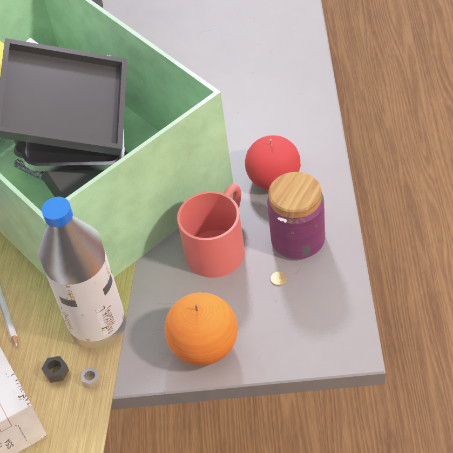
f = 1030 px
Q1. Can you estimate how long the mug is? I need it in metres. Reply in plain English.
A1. Roughly 0.1 metres.

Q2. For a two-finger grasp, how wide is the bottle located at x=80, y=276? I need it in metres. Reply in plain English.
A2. About 0.07 metres.

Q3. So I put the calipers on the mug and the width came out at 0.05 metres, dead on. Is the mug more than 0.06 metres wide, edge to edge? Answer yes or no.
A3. no

